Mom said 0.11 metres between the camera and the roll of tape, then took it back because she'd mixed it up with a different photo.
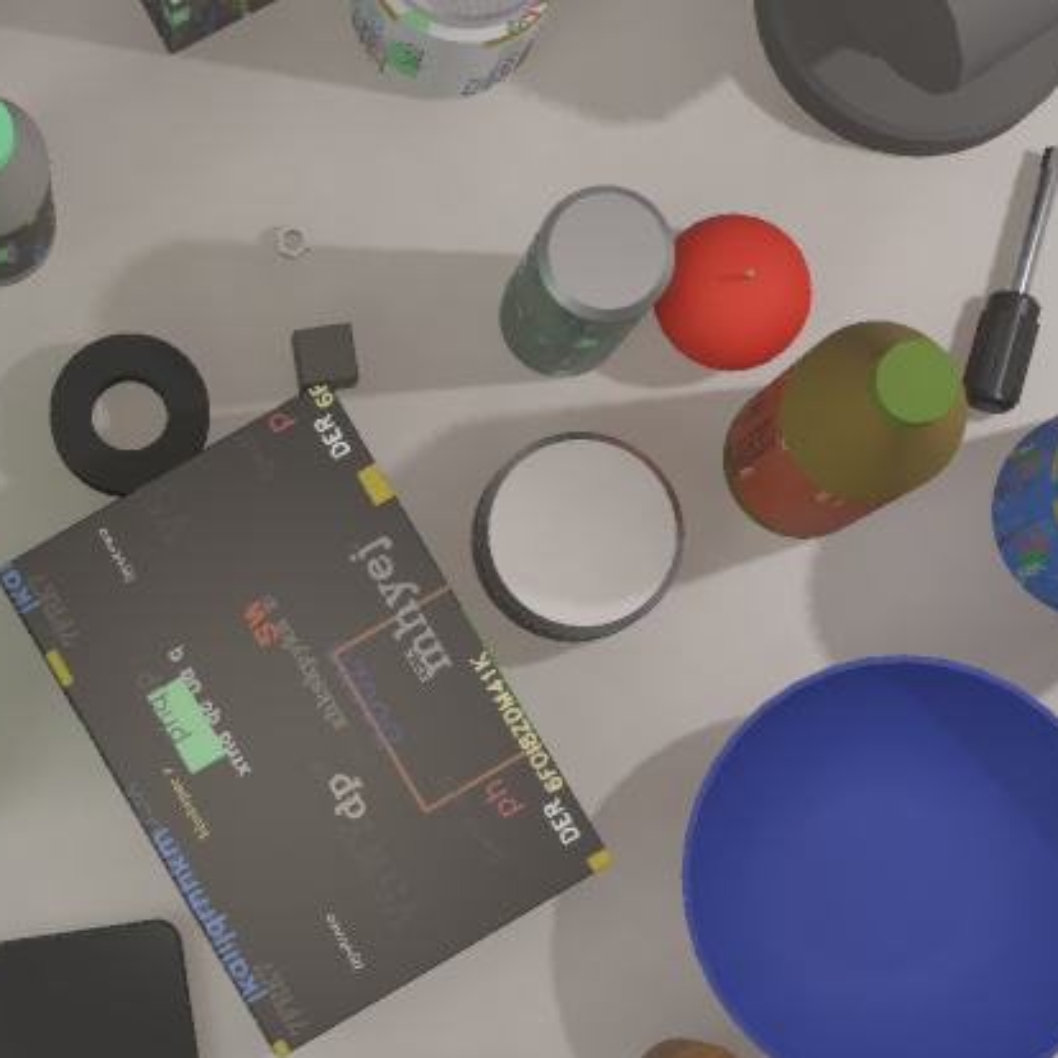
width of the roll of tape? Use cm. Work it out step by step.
Depth ≈ 130.0 cm
Edge pixels: (57, 448), (195, 368)
Size in the image = √((195 − 57)² + (448 − 368)²) = 160 px
Focal length ≈ 3120 px
True size = depth × size in the image / focal length = 130.0 × 160 / 3120 = 6.7 cm
